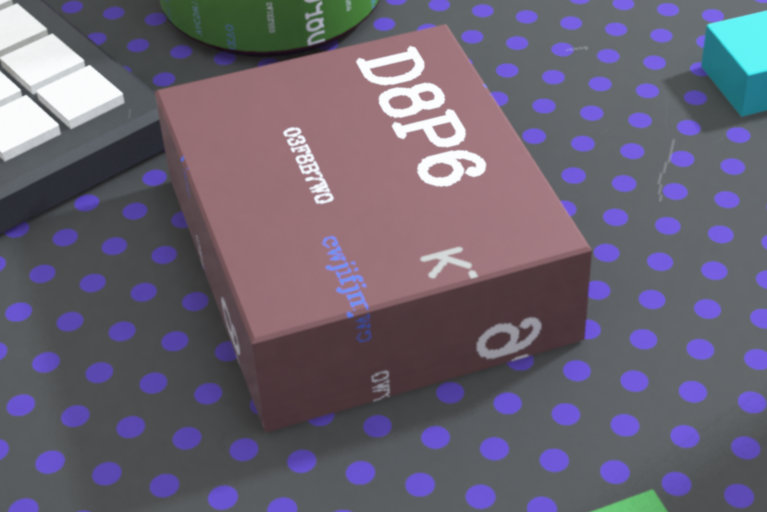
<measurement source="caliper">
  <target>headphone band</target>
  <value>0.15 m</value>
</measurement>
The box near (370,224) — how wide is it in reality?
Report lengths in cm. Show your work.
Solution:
Depth ≈ 34.9 cm
Edges: (201, 264), (536, 166)
Span in the image = √((536 - 201)² + (264 - 166)²) = 349 px
Focal length ≈ 1500 px
Physical span = depth × span in the image / focal length = 34.9 × 349 / 1500 = 8.1 cm
